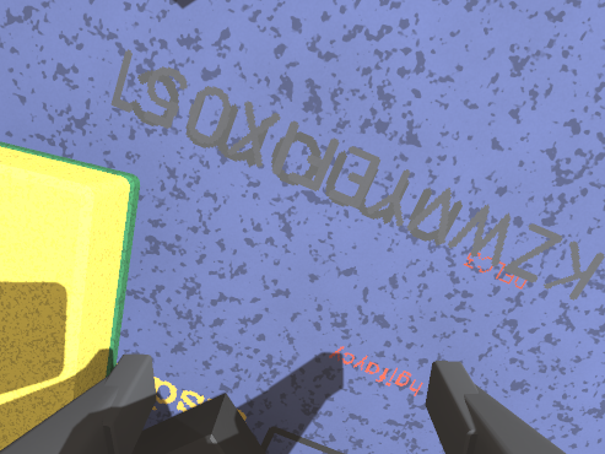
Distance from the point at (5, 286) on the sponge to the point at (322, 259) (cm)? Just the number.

8.6

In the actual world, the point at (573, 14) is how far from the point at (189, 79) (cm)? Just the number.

10.5

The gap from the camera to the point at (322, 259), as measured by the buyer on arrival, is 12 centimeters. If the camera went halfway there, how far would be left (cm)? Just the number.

6

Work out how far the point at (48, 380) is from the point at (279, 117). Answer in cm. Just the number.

9.5

